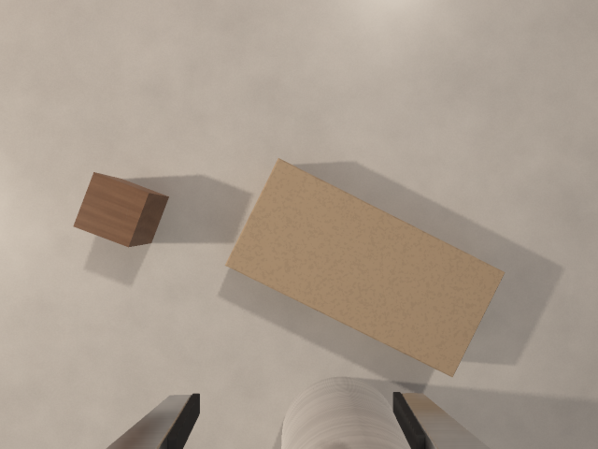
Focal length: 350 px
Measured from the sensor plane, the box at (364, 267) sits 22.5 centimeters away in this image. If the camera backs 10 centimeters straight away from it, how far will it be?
That would be 32.5 centimeters.

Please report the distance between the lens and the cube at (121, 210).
21.6 centimeters.

